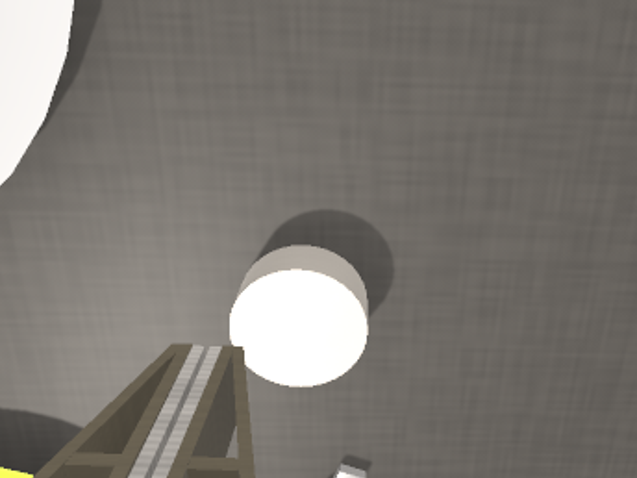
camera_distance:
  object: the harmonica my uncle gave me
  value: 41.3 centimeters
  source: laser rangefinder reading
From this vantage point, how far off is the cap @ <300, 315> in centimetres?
20.9
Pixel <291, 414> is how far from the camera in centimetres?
25.3
